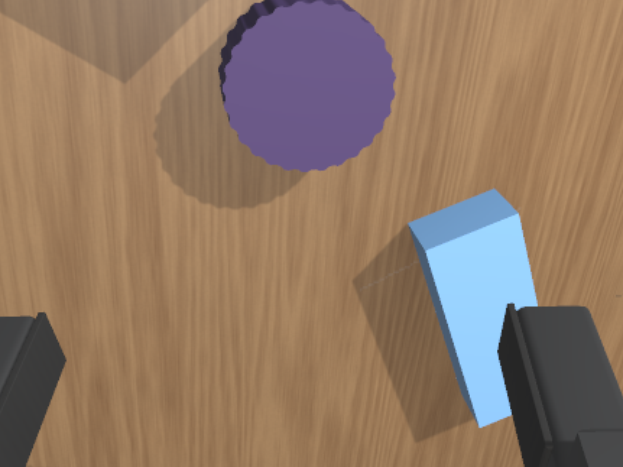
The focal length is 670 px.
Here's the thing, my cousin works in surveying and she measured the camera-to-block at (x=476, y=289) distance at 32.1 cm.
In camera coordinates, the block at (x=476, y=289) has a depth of 32.1 cm.
